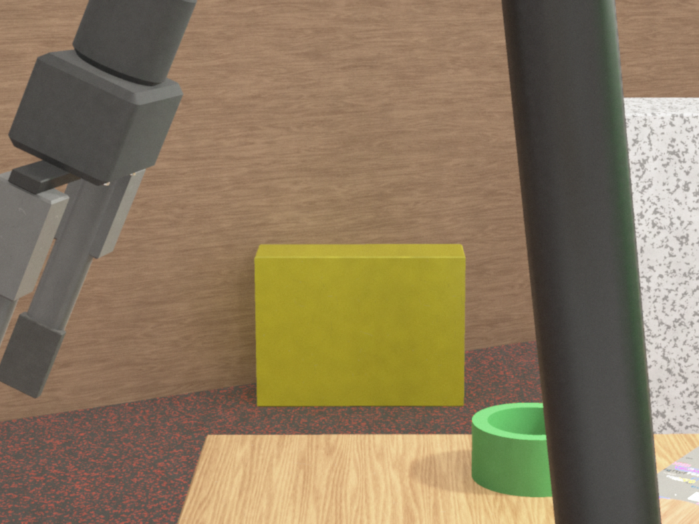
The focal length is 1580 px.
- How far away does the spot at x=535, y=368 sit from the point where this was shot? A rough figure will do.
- 194 inches.
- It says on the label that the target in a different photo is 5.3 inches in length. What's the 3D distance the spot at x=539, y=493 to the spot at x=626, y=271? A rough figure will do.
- 26 inches.
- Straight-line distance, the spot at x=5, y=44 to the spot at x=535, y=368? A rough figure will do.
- 74 inches.
